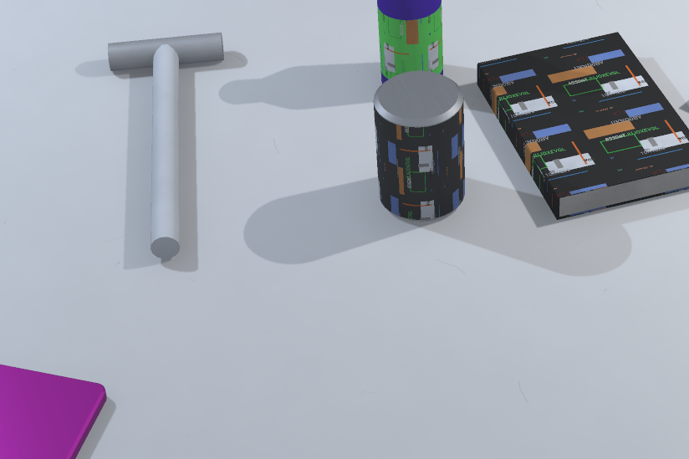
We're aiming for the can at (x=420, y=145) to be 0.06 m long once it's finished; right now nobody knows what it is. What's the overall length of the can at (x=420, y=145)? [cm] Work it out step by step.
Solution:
Depth ≈ 143.3 cm
Endpoints: (418, 71), (420, 220)
Span in pixels = √((420 - 418)² + (220 - 71)²) = 149 px
Focal length ≈ 1710 px
Real span = depth × span in pixels / focal length = 143.3 × 149 / 1710 = 12.5 cm
